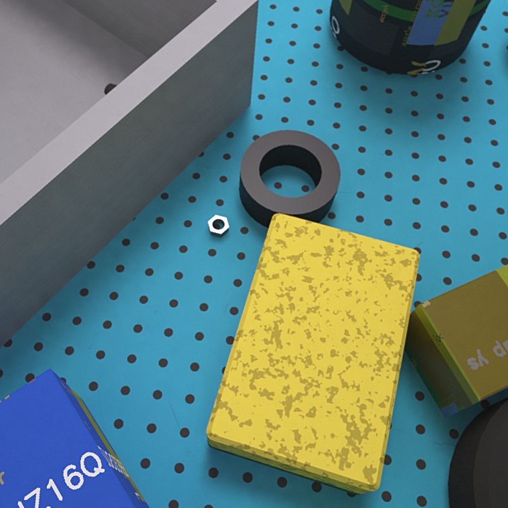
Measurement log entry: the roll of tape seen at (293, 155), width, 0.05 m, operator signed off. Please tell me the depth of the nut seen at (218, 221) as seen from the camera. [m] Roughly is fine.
0.29 m

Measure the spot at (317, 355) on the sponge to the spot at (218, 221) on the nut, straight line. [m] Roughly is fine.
0.09 m

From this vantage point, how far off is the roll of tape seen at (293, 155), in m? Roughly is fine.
0.3 m

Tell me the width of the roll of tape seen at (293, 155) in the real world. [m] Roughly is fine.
0.05 m

